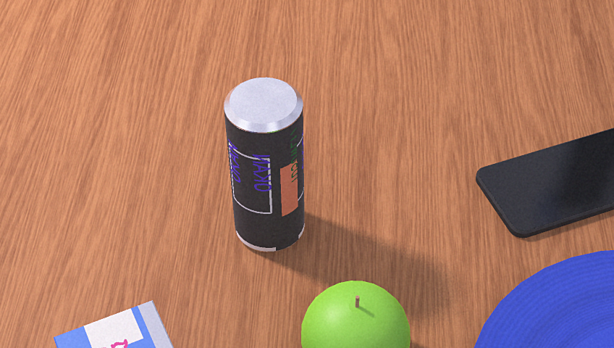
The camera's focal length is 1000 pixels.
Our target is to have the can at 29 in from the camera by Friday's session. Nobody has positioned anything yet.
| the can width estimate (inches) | 2 |
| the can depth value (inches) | 27 |
